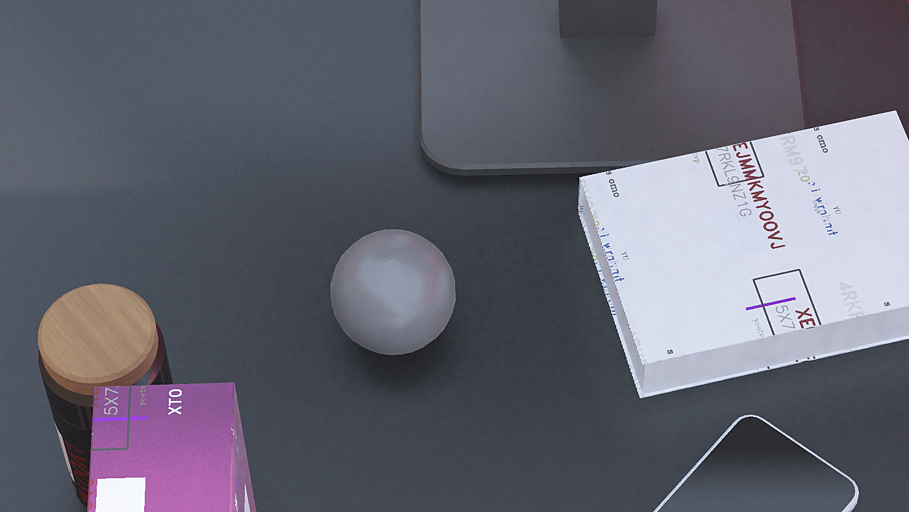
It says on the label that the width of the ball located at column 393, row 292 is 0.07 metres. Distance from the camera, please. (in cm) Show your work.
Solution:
Actual span ≈ 7.0 cm, as given
Edges: (348, 336), (437, 247)
Apparent span = √((437 - 348)² + (336 - 247)²) = 126 px
Focal length ≈ 2630 px
Distance from the camera = focal length · actual span / apparent span = 2630 · 7.0 / 126 = 146.1 cm
